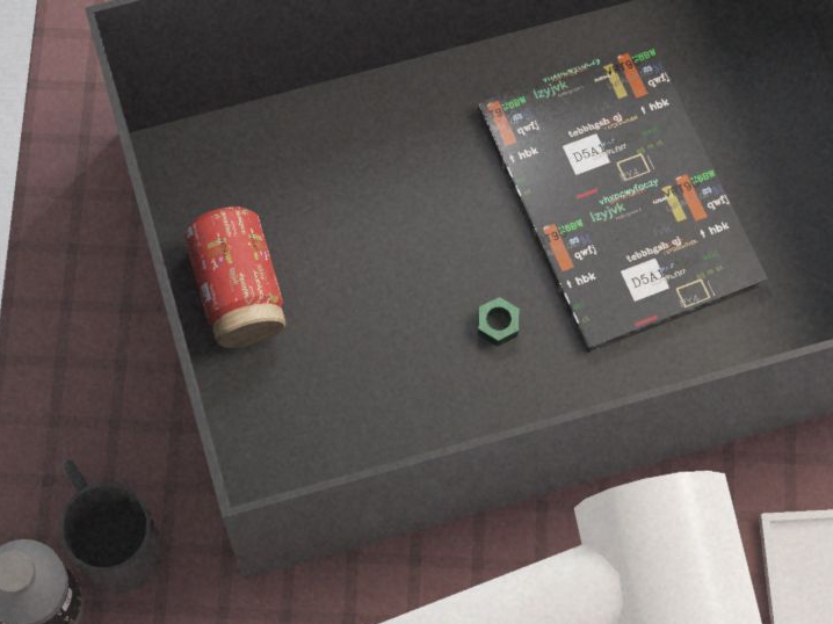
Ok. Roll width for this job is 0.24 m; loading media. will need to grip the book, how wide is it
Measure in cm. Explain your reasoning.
Depth: about 159.9 cm
Endpoints: (534, 233), (706, 155)
Size in the image = sqrt((706 - 534)^2 + (233 - 155)^2) = 189 px
Focal length: about 1930 px
Actual size = depth * size in the image / focal length = 159.9 * 189 / 1930 = 15.7 cm
